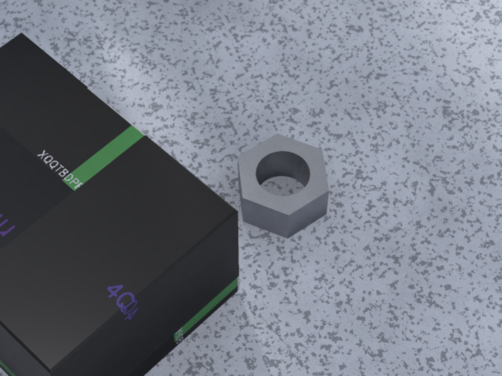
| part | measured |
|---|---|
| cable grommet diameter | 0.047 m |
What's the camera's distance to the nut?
Approximately 0.453 m.
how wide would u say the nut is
Approximately 0.033 m.
